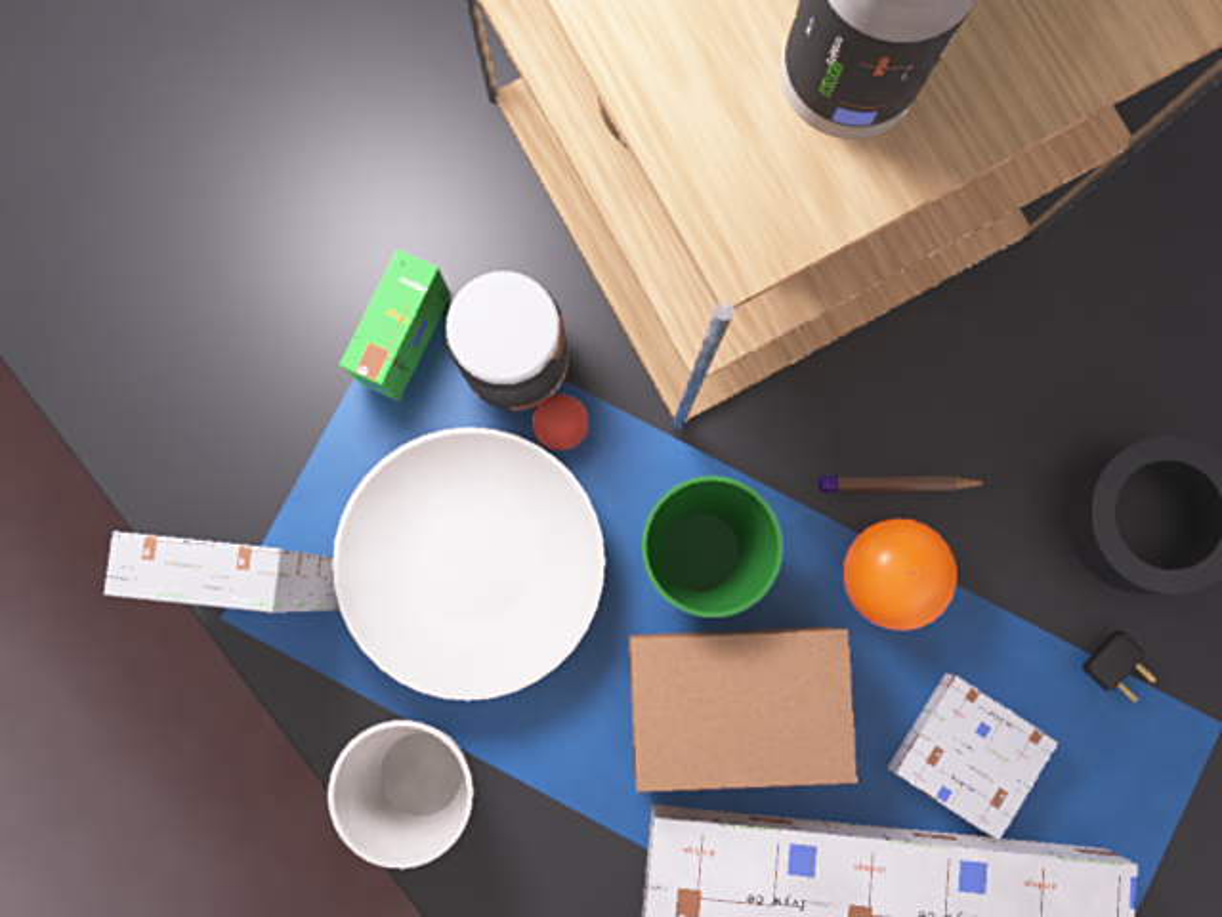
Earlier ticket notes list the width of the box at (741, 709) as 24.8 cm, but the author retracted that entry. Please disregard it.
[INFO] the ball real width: 3.7 cm
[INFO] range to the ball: 88.3 cm
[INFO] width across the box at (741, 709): 9.9 cm
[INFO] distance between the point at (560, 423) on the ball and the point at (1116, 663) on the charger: 42.5 cm
